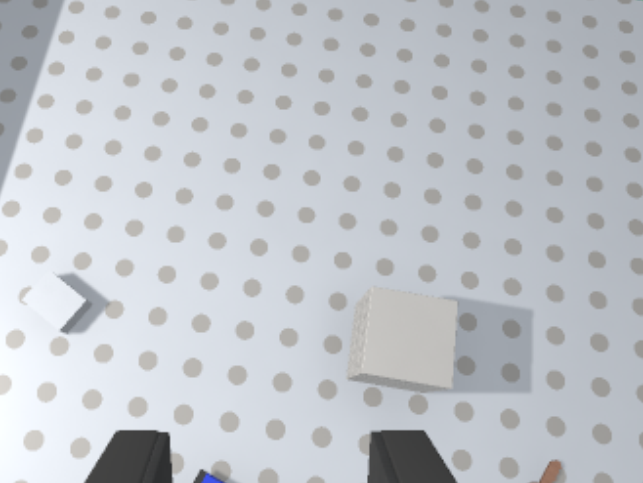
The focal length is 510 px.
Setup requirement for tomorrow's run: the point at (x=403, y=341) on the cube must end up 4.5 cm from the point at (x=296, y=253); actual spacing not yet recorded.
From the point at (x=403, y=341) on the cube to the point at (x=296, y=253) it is 10.7 cm.
